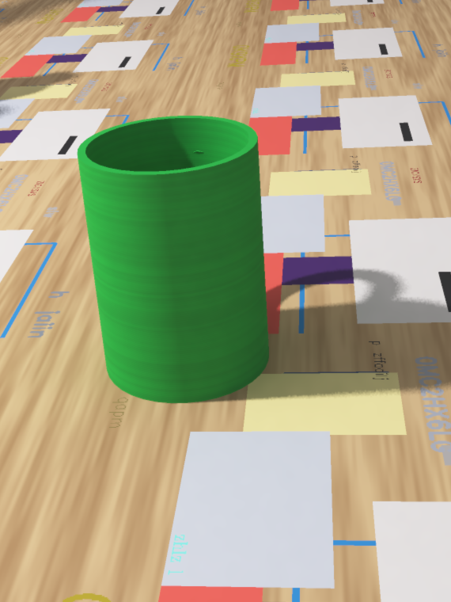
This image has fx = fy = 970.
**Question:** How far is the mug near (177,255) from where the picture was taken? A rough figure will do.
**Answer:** 34 cm

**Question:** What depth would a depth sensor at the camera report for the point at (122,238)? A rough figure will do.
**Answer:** 34 cm

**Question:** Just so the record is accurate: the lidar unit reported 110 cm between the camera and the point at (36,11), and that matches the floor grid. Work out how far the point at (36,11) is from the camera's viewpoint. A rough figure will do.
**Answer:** 110 cm

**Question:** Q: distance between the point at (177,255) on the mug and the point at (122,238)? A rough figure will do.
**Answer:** 2 cm

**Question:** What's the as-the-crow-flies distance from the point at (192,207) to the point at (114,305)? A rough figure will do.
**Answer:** 5 cm

